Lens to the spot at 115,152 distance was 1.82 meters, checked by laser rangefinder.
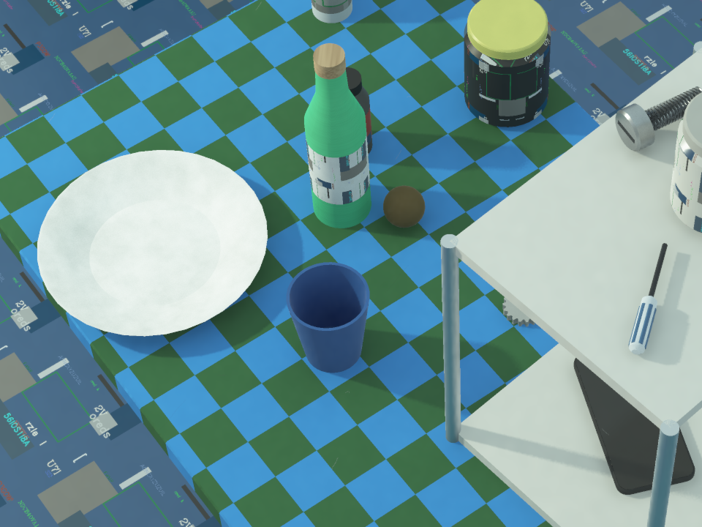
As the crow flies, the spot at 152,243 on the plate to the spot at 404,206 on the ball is 0.22 meters.
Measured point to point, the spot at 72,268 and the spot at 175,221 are 0.1 meters apart.
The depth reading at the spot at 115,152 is 1.82 meters.
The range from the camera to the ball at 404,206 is 1.73 meters.
